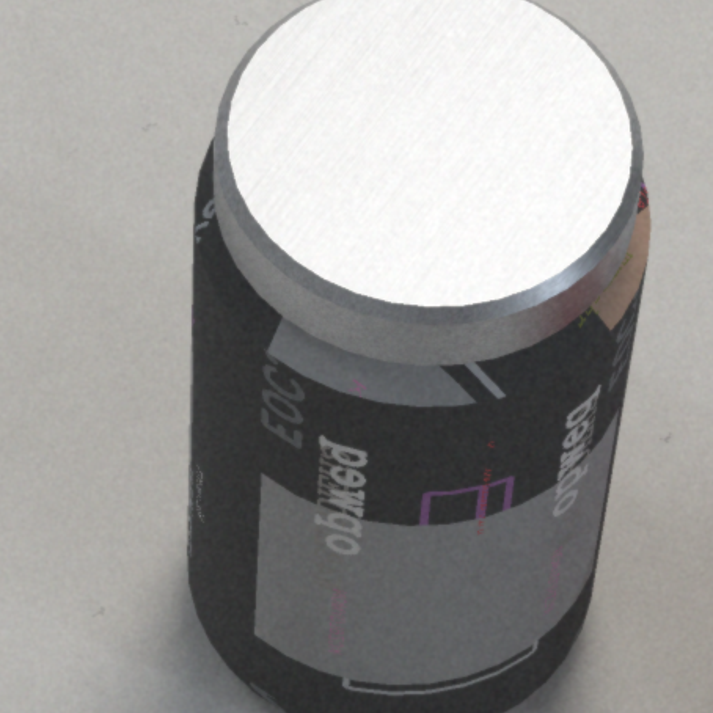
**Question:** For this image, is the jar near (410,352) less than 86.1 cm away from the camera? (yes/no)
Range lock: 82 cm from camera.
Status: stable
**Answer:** Yes

